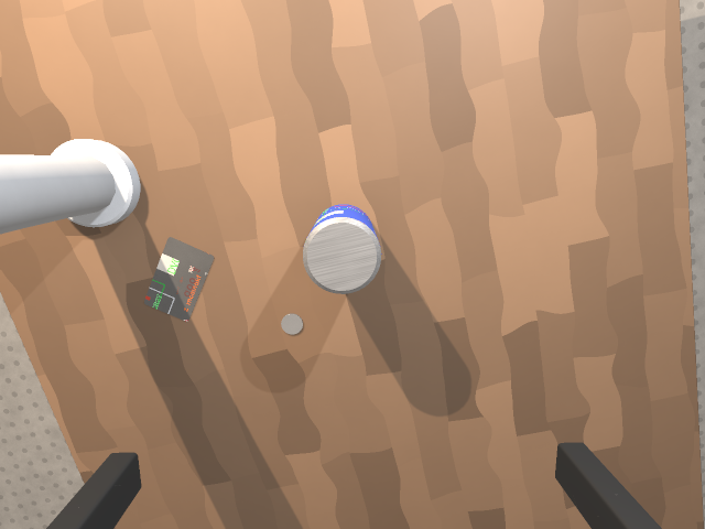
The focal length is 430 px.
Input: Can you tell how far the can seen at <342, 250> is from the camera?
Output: Roughly 35.3cm.
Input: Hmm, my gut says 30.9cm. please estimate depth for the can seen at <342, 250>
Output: Roughly 35.3cm.
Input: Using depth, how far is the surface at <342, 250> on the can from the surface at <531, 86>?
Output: Roughly 27.2cm.
